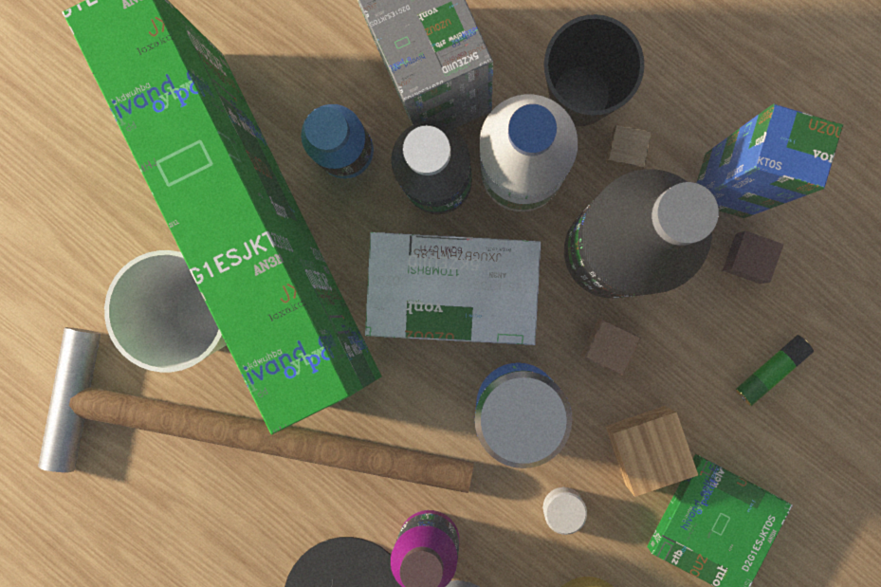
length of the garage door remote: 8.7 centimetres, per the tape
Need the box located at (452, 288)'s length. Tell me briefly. That's around 12.2 centimetres.
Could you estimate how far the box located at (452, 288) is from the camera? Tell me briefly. I'd say 72.4 centimetres.
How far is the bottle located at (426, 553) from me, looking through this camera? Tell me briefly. 69.9 centimetres from the camera.
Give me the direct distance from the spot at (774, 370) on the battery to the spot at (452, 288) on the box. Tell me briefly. 26.1 centimetres or so.
